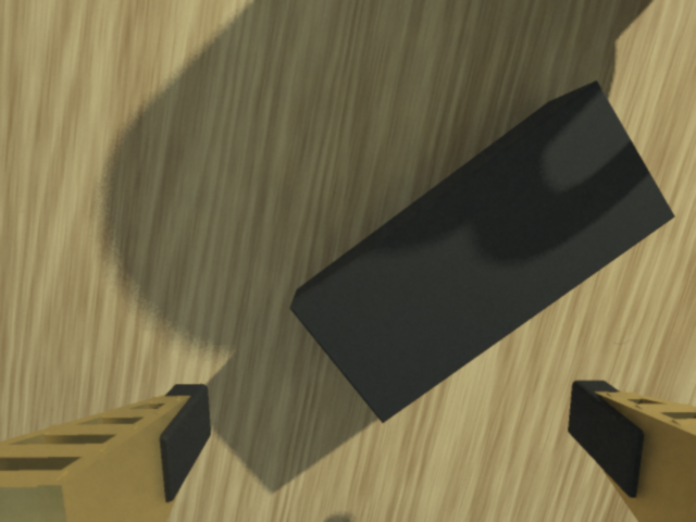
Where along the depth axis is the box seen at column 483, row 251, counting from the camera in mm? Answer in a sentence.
The depth of the box seen at column 483, row 251 is 106 millimetres.
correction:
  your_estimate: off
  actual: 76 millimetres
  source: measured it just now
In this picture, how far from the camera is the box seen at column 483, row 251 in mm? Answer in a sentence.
The box seen at column 483, row 251 is at a depth of 76 millimetres.
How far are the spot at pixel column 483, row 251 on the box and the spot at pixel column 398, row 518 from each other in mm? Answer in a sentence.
The direct distance between the spot at pixel column 483, row 251 on the box and the spot at pixel column 398, row 518 works out to 78 millimetres.
